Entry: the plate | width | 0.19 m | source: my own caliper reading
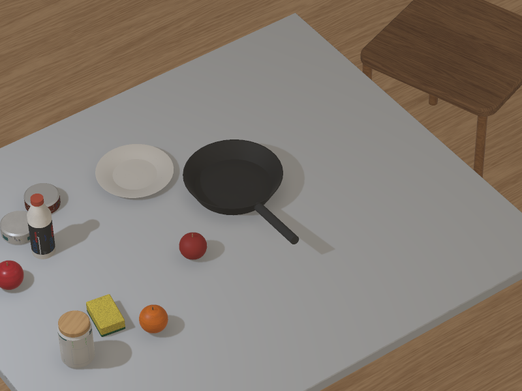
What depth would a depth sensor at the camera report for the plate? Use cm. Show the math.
Actual size = 19.0 cm (as stated)
Endpoints: (95, 171), (173, 171)
Size in pixels = 173 − 95 = 78 px
Focal length ≈ 2040 px
Distance from the camera = focal length × actual size ÷ size in pixels = 2040 × 19.0 ÷ 78 = 496.9 cm
